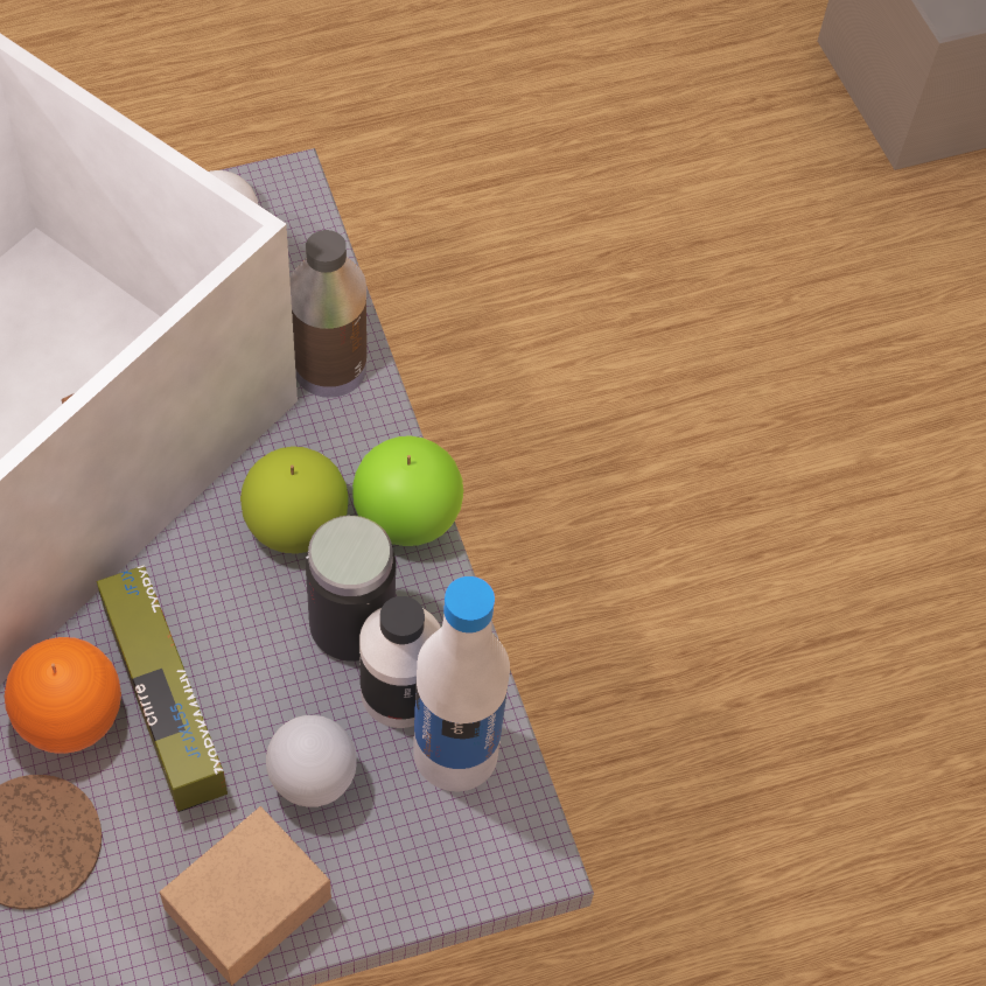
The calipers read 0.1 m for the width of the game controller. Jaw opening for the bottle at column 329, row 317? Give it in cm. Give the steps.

Distance from the camera ≈ 139.3 cm
Endpoints: (292, 313), (365, 313)
Size in the image = 365 - 292 = 73 px
Focal length ≈ 1840 px
True size = distance from the camera × size in the image / focal length = 139.3 × 73 / 1840 = 5.5 cm
